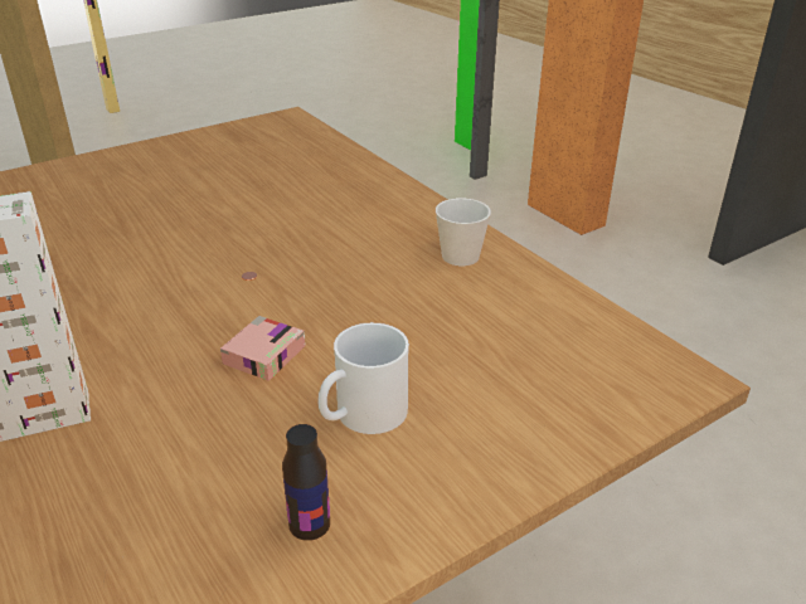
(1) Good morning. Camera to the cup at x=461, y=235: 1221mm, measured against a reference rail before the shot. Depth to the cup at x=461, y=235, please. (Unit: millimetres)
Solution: 1221mm
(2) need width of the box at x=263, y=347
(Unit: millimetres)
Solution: 89mm
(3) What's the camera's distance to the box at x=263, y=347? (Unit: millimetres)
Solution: 1035mm
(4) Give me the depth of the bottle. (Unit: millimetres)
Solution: 762mm
